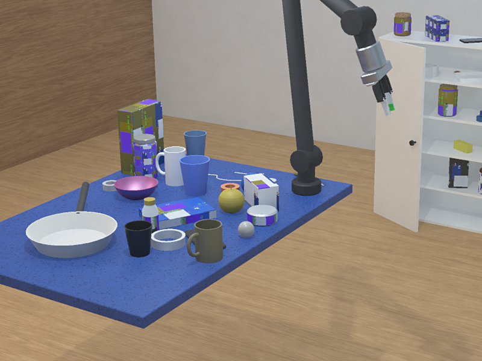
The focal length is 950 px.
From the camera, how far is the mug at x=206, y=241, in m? 2.38 meters
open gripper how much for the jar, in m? 0.07 meters
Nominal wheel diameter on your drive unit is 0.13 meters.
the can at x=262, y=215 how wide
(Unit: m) 0.08 meters
